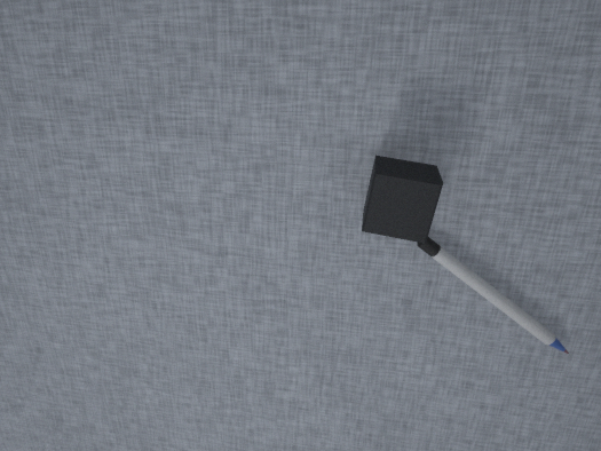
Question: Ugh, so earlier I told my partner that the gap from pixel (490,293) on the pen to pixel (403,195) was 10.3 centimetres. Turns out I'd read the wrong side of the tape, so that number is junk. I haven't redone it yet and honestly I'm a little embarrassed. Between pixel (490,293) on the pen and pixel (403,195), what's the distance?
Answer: About 9.9 centimetres

